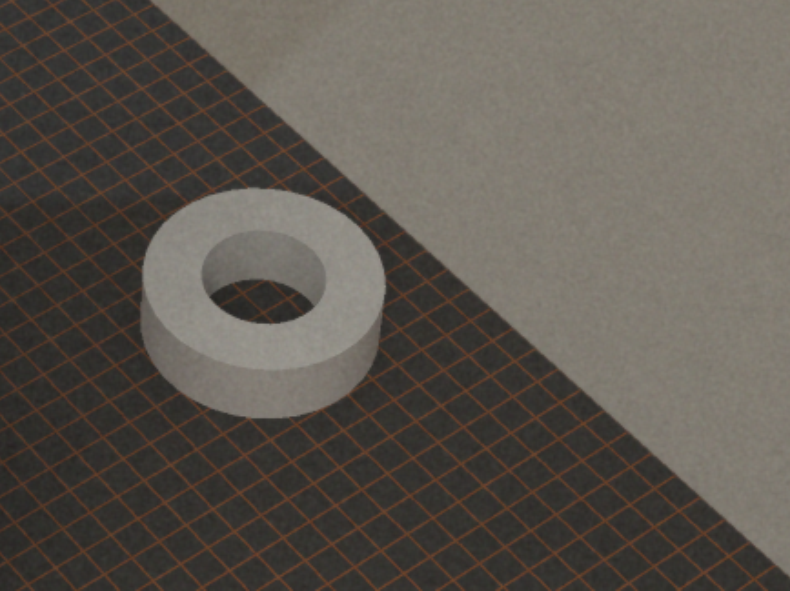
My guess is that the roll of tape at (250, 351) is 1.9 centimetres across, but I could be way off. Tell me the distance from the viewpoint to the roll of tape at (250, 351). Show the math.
Physical span: about 6.0 cm
Opposite edges: (143, 298), (381, 308)
Apparent span = sqrt((381 - 143)^2 + (308 - 298)^2) = 238 px
Focal length: about 3150 px
Depth = focal length * physical span / apparent span = 3150 * 6.0 / 238 = 79.4 cm
